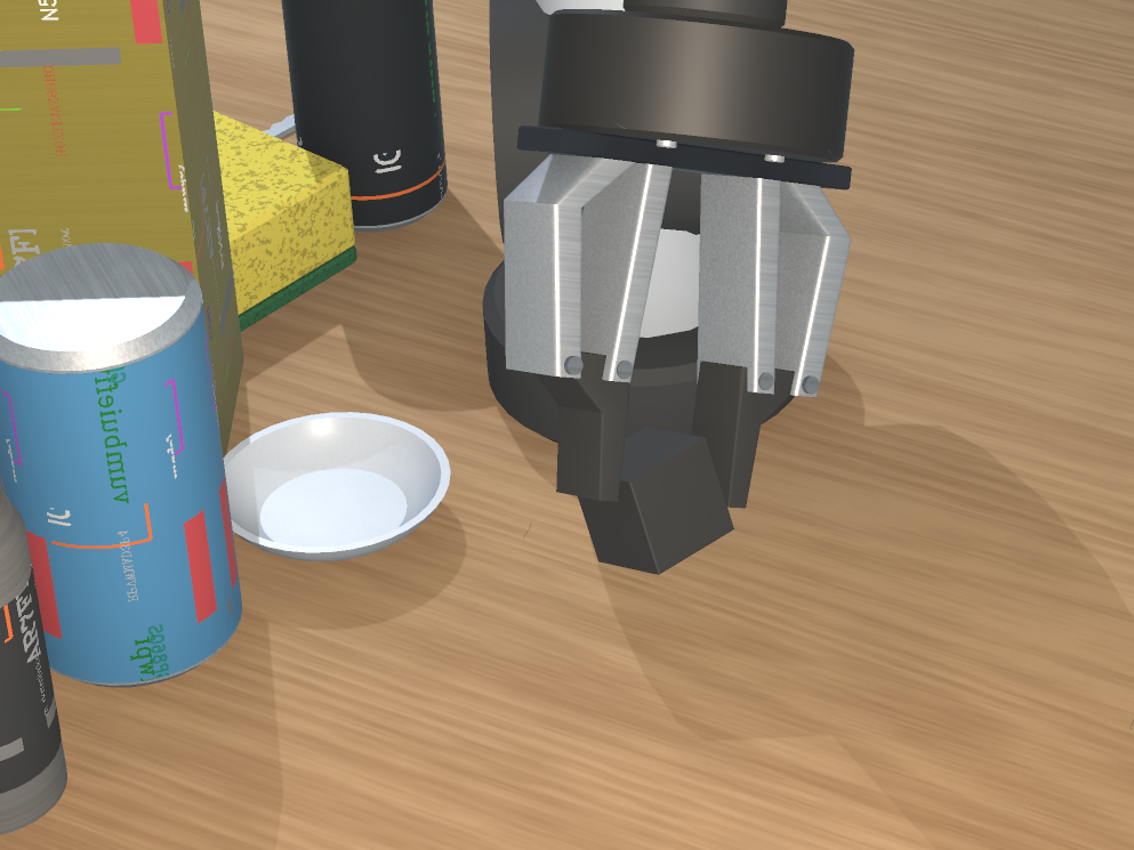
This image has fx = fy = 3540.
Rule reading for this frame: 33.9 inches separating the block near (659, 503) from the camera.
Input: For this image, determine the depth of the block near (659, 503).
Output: 33.9 inches.
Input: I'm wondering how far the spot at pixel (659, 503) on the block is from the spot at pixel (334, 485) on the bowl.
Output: 12.1 inches.
